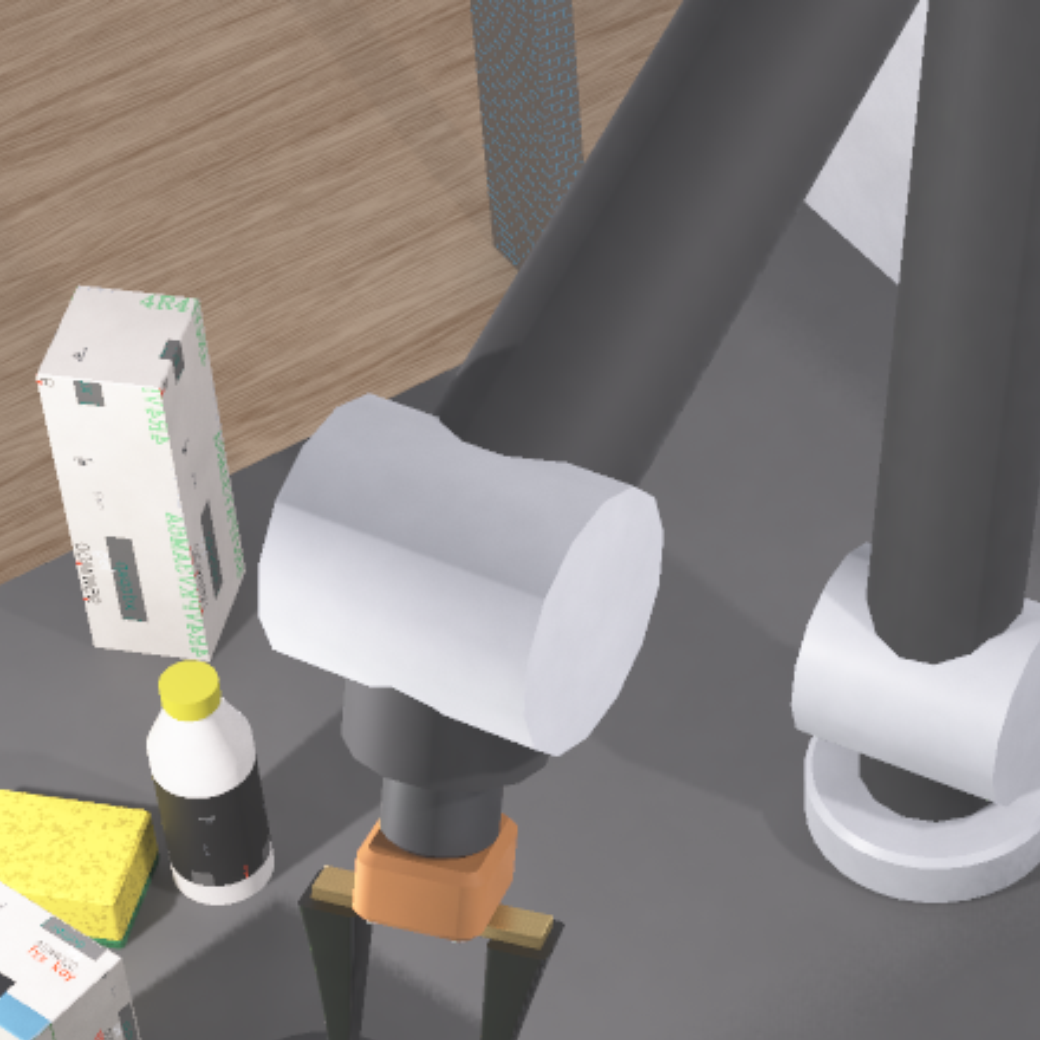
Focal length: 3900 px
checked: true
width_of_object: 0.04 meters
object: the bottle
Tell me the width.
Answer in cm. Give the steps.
Physical span ~ 4.0 cm (from the question)
Answer: 4.0 cm
